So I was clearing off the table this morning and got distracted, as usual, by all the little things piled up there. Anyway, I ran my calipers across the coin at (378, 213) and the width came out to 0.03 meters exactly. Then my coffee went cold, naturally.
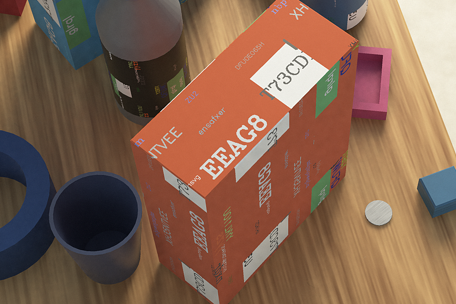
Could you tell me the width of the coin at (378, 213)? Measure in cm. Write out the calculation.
Physical span = 3.0 cm (from the question)
Answer: 3.0 cm
